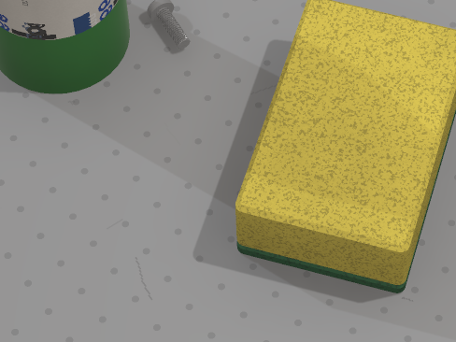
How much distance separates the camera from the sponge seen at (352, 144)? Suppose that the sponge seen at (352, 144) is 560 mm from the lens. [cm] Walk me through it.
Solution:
Depth ≈ 56.0 cm (given)
Answer: 56.0 cm
